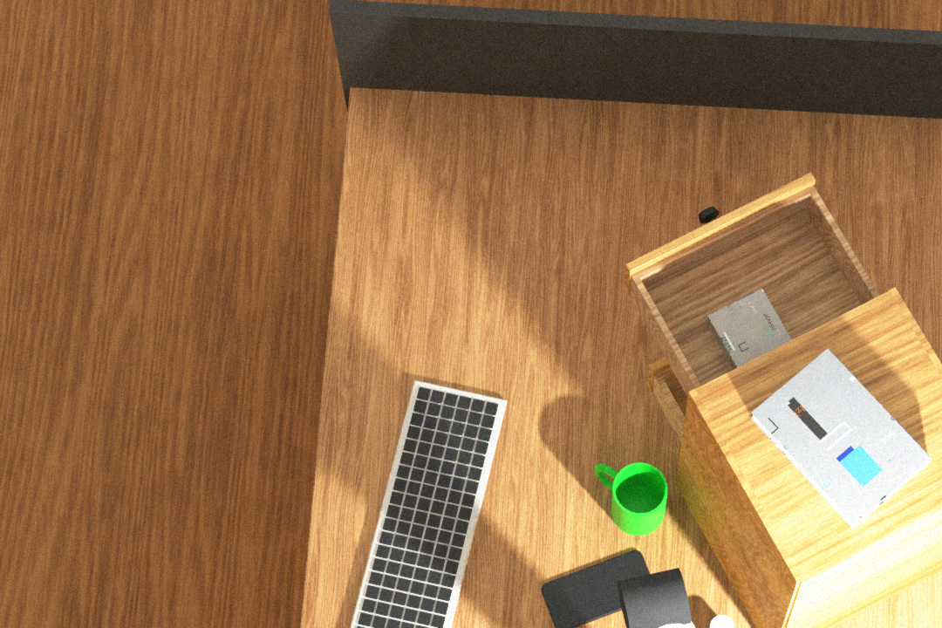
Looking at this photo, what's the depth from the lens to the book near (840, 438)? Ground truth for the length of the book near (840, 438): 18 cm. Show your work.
Real span = 18.0 cm (your figure)
Edges: (788, 381), (893, 494)
Span in pixels = √((893 - 788)² + (494 - 381)²) = 154 px
Focal length ≈ 2740 px
Depth = focal length × real span / span in pixels = 2740 × 18.0 / 154 = 320.3 cm
